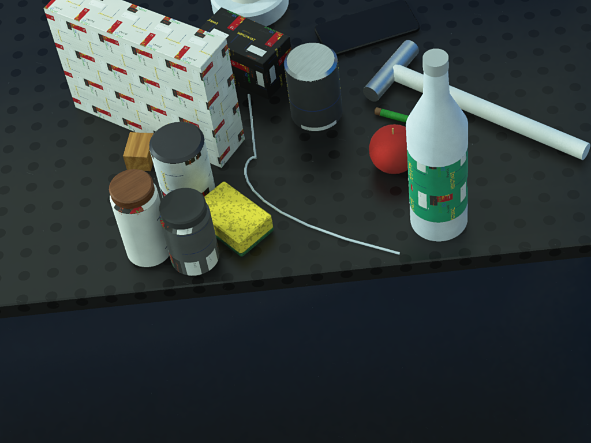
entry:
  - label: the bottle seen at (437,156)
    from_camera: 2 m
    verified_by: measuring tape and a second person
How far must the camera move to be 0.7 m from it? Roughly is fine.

That comes to 1.3 m.

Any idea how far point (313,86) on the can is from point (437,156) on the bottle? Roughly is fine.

It comes to 0.3 m.

